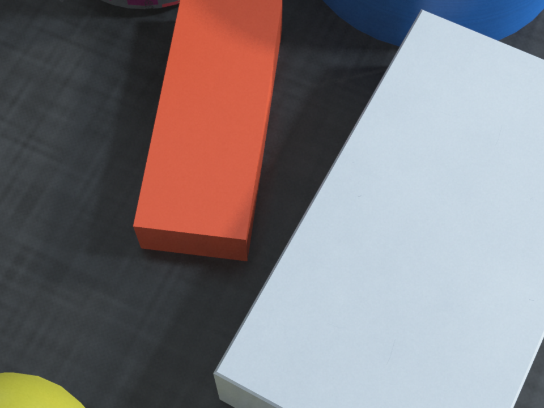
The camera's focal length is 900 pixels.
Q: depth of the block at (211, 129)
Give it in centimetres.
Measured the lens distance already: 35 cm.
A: 35 cm
